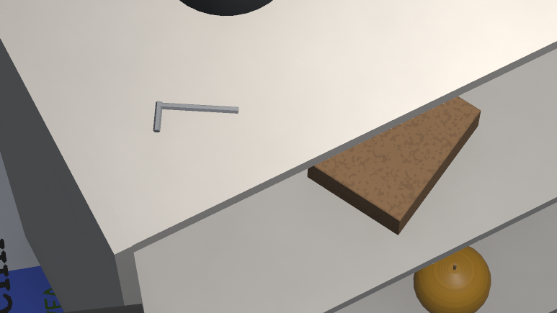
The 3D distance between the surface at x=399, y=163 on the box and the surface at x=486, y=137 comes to 0.08 metres.
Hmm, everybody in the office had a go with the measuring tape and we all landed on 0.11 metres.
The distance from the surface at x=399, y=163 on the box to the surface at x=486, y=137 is 0.11 metres.
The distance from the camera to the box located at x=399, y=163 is 2.26 metres.
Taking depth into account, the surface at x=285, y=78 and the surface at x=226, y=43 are 0.06 metres apart.
